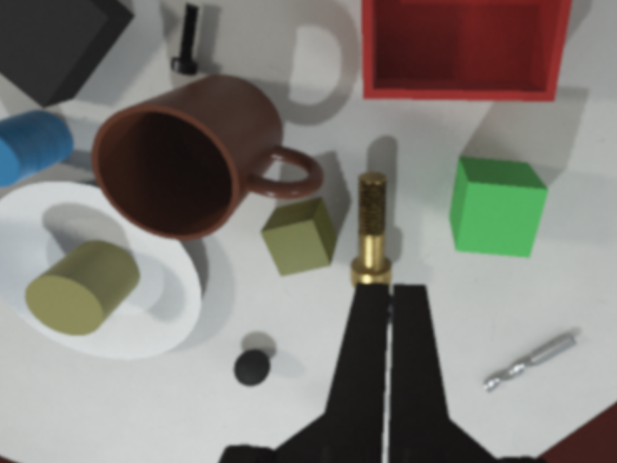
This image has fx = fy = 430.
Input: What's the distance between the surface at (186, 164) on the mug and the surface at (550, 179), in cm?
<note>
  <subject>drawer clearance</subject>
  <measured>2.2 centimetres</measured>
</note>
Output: 24.9
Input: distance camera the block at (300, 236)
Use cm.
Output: 29.2
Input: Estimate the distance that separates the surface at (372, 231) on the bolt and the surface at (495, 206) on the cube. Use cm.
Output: 8.7
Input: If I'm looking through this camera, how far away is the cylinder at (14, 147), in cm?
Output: 29
